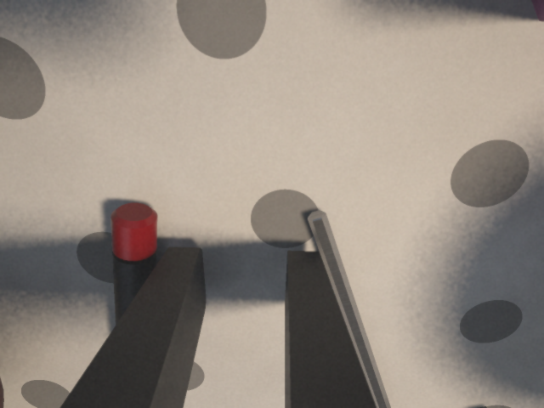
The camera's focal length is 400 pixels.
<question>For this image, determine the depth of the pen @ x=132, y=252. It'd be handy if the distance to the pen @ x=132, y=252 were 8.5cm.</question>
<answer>7.7cm.</answer>
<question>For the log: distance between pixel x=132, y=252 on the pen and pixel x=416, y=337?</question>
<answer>7.1cm.</answer>
